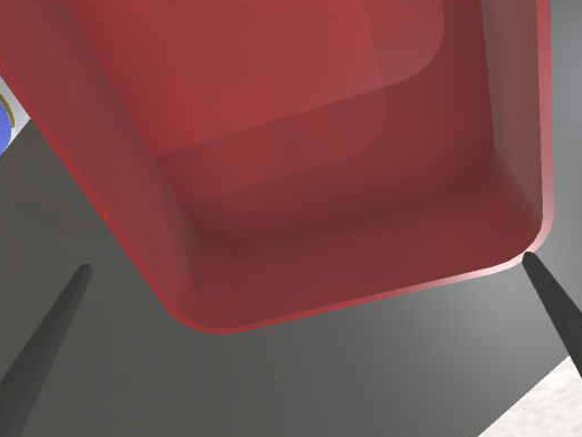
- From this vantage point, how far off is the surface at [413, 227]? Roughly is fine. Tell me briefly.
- Approximately 13 inches.
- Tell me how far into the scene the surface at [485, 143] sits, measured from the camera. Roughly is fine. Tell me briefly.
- Somewhere near 12 inches.
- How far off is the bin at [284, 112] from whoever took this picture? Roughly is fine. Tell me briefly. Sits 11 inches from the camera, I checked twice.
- Depth: 11 inches.
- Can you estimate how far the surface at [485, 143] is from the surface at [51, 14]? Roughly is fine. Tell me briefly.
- It comes to 9 inches.
